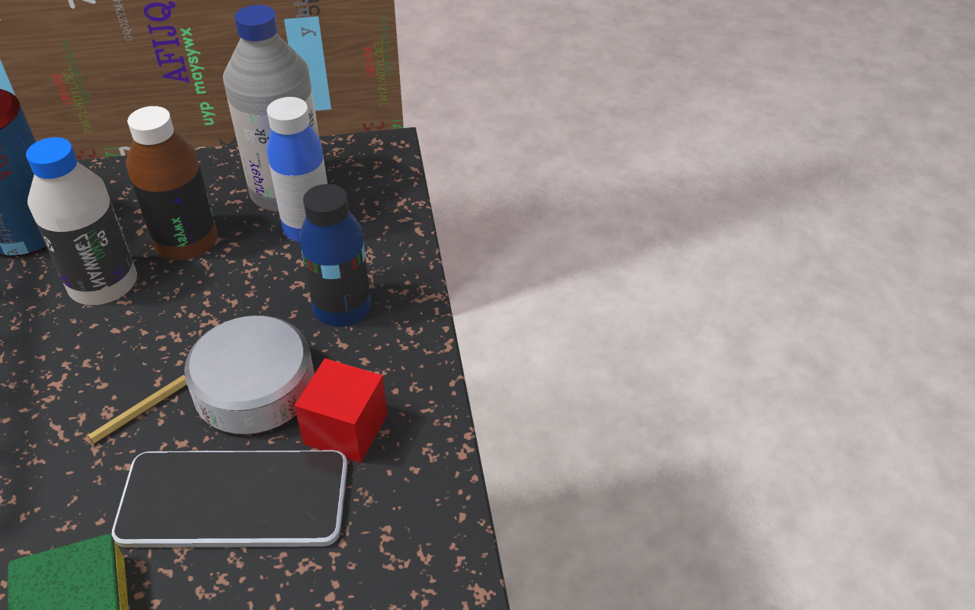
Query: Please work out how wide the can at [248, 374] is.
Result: Something like 3.2 inches.
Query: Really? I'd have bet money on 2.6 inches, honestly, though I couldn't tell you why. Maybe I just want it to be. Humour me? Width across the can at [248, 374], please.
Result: 3.2 inches, roughly.
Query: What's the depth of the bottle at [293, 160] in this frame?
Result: 28.6 inches.
